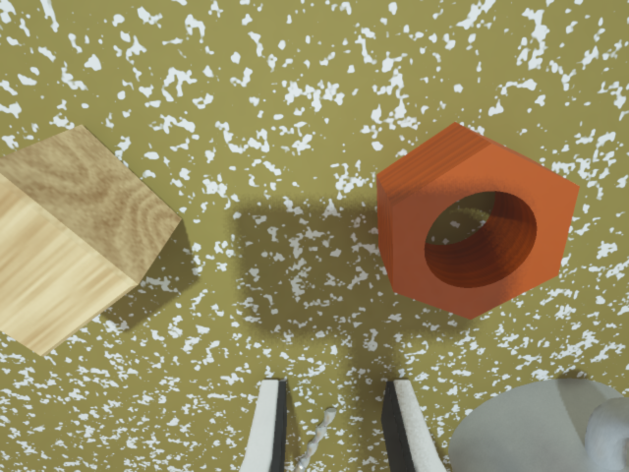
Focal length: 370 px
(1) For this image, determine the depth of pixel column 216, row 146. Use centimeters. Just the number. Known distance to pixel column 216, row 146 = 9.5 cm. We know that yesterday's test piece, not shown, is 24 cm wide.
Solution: 9.5
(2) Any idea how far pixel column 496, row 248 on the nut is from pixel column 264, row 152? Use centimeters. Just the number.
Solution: 6.6
